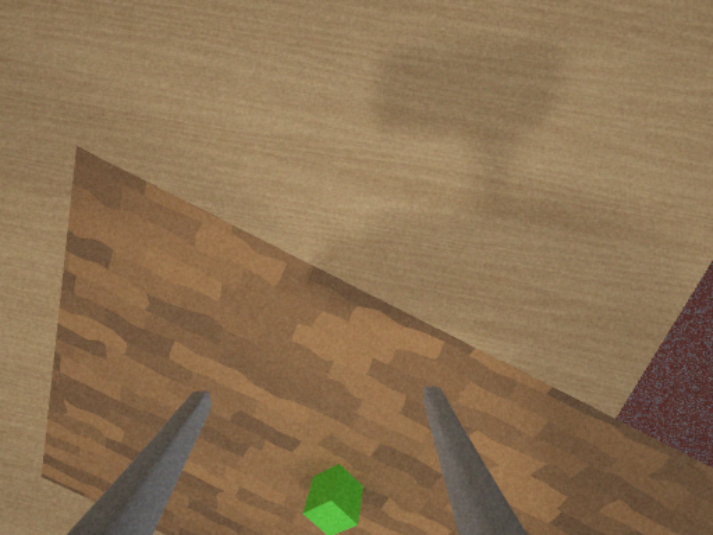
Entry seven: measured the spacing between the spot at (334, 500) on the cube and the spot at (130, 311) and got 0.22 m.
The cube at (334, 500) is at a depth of 0.272 m.
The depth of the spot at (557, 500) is 0.276 m.
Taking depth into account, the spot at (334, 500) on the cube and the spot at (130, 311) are 0.22 m apart.
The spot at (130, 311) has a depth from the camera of 0.27 m.
